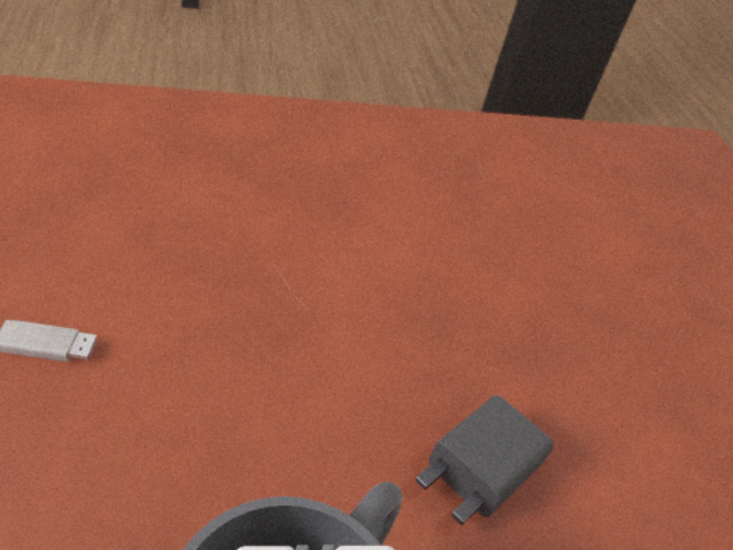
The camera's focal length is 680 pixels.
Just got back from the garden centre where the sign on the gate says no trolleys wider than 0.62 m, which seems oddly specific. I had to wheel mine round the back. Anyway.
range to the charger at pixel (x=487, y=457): 0.308 m
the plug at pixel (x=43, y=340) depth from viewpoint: 0.331 m
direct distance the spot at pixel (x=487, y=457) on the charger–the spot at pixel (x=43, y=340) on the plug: 0.22 m
